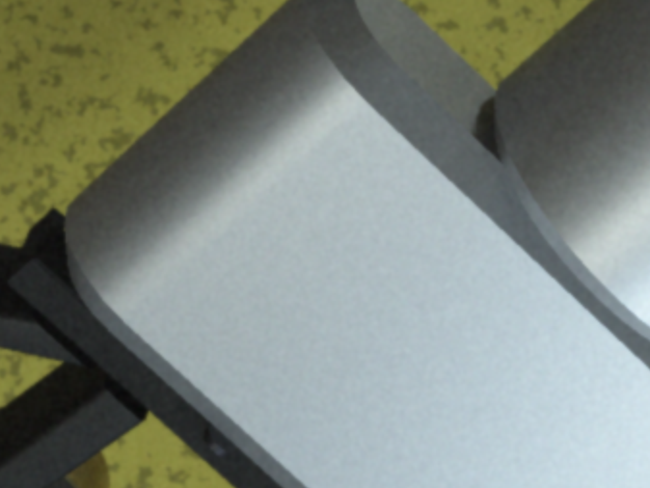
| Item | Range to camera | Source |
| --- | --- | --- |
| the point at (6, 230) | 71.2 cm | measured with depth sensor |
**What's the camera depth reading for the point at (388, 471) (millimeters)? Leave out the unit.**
387

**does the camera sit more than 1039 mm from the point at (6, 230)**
No.

